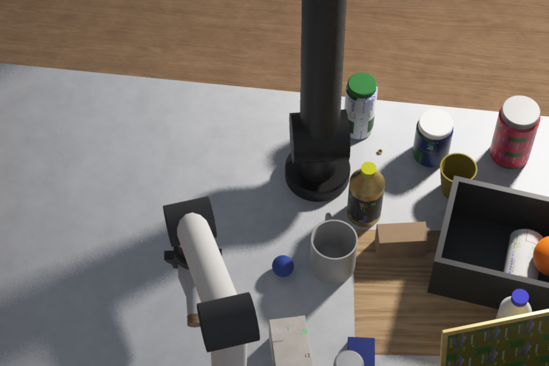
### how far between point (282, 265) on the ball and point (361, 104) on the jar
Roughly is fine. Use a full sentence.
Between point (282, 265) on the ball and point (361, 104) on the jar, the distance is 0.4m.

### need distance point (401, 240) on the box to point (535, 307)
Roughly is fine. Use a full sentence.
Point (401, 240) on the box and point (535, 307) are 0.3m apart.

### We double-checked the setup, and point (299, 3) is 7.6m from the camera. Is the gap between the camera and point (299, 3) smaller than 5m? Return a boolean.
false

